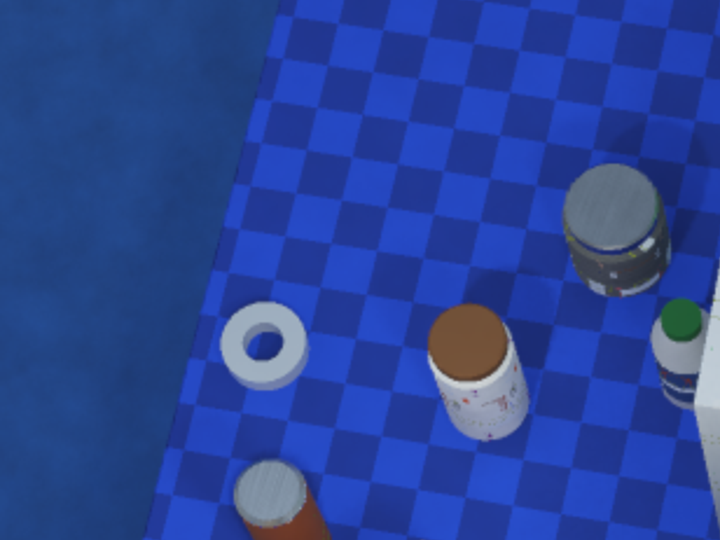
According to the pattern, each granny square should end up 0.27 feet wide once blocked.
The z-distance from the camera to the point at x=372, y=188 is 10.6 feet.
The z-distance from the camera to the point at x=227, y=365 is 10.5 feet.
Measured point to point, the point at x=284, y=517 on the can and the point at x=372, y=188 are 1.1 feet apart.
